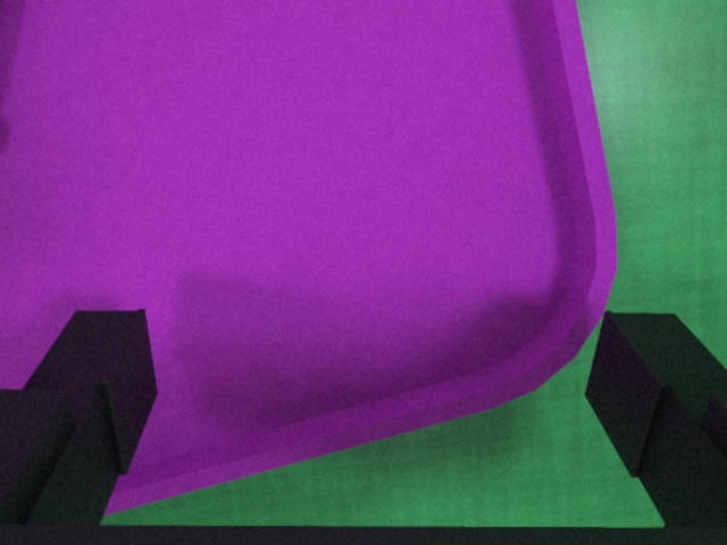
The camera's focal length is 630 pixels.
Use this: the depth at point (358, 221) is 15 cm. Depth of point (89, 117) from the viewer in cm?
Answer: 14
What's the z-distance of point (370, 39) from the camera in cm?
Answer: 14.1
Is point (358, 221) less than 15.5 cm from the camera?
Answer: yes
